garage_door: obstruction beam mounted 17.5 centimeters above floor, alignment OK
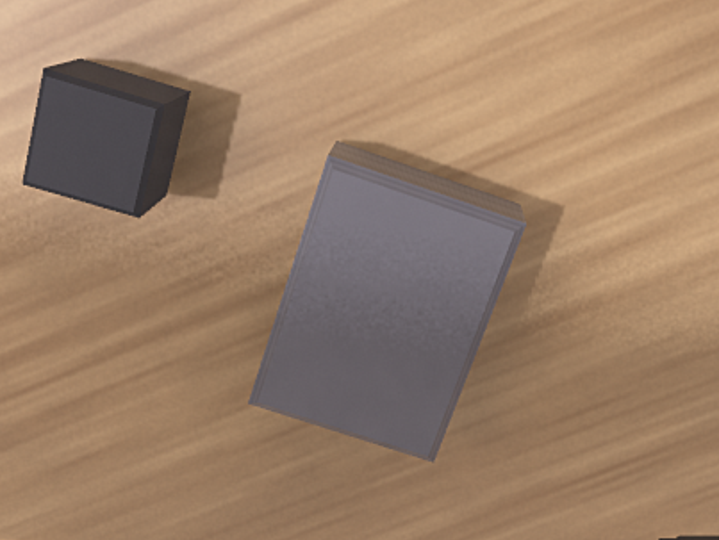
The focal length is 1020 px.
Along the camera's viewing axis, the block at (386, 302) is 14.5 centimeters out.
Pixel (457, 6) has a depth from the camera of 14.7 centimeters.
